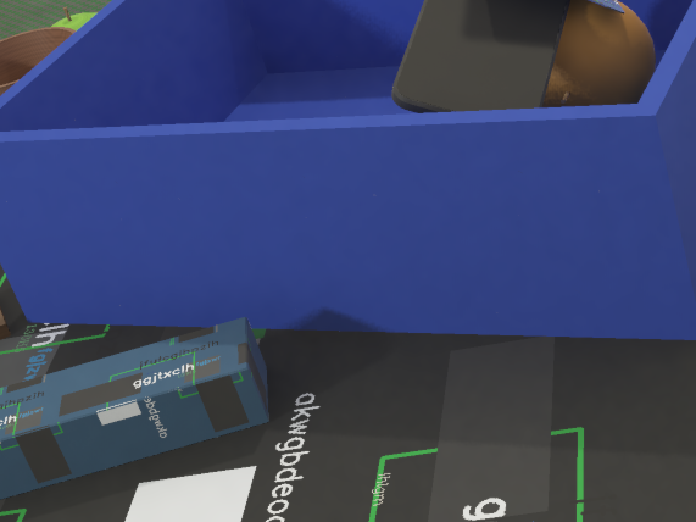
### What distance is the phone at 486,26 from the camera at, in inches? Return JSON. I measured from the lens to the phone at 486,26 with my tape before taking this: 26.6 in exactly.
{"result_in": 26.6}

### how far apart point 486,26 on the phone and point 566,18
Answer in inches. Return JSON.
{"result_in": 1.7}

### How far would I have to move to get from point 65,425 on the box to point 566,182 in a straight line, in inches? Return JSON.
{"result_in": 8.4}

